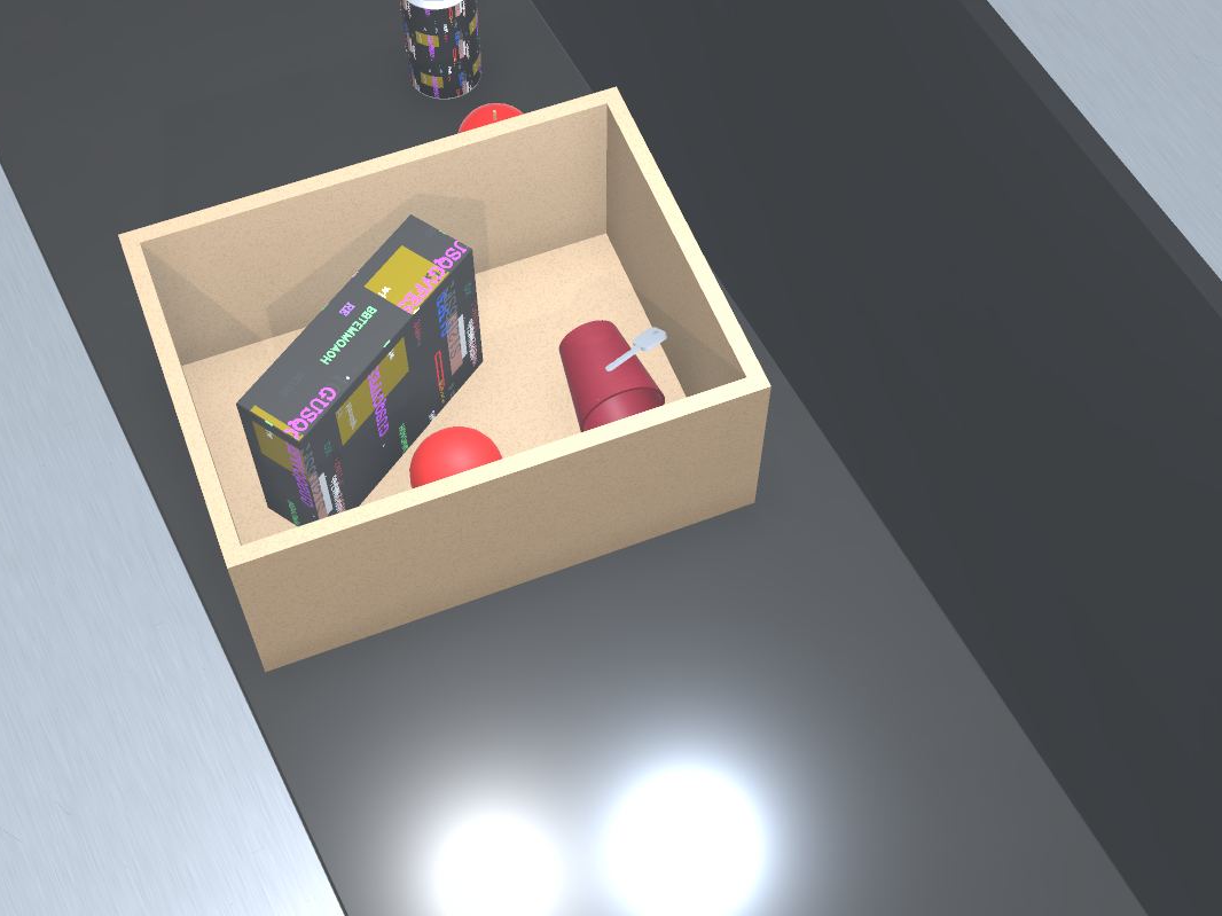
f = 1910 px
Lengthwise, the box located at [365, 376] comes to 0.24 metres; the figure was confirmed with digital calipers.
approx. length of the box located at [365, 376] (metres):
0.24
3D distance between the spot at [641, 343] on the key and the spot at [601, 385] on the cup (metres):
0.05
